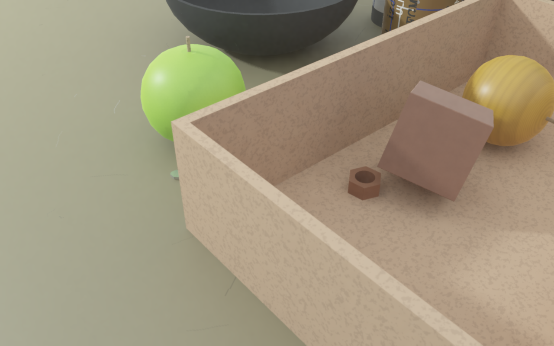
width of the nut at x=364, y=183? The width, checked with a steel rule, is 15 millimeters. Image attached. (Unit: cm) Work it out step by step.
Actual size = 1.5 cm (given)
No estimate is needed, so the answer is 1.5 cm.
